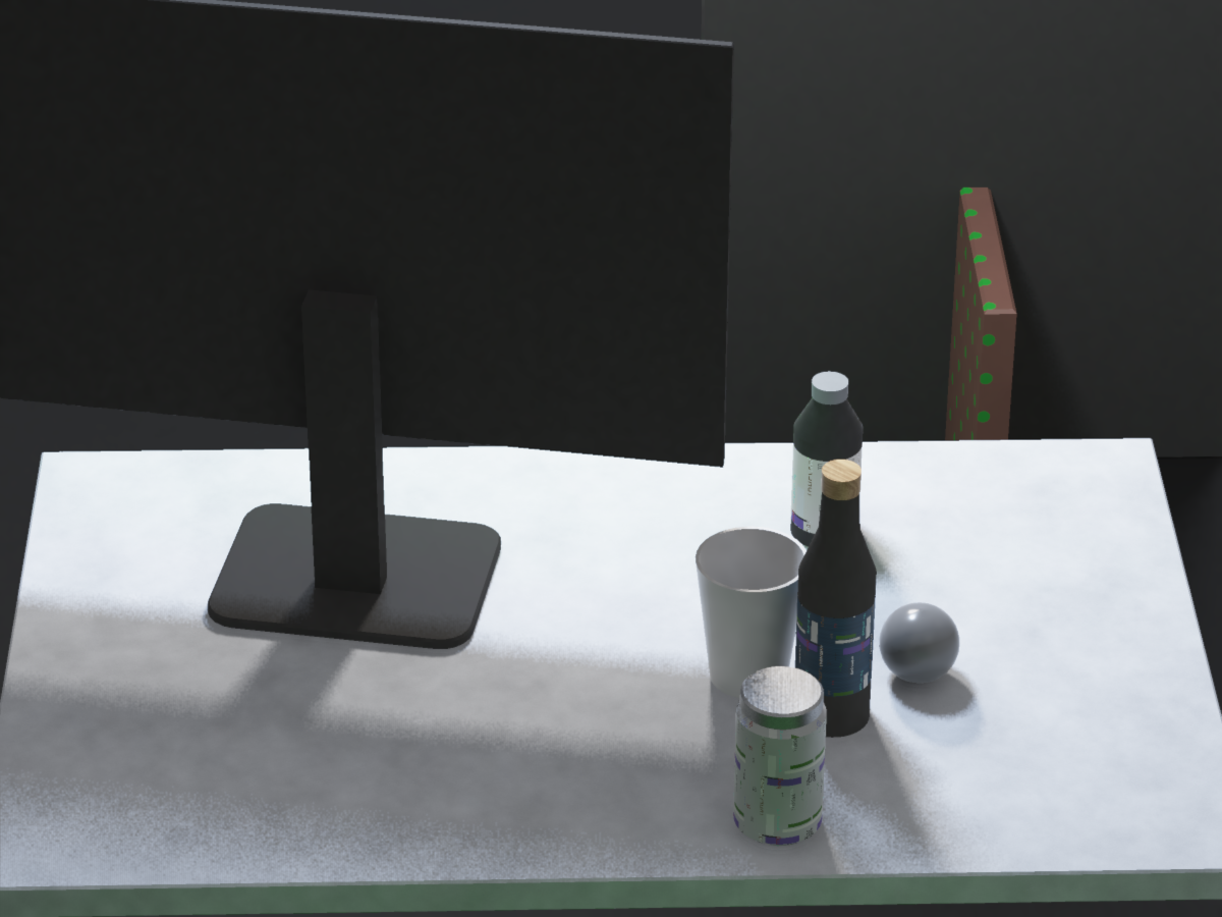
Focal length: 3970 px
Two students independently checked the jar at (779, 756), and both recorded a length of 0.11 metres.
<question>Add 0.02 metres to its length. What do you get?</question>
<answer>0.13 metres</answer>
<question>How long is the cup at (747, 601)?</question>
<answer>0.11 metres</answer>
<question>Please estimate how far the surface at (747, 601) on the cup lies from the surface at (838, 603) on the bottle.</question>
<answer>0.07 metres</answer>
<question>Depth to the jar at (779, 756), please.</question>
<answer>2.37 metres</answer>
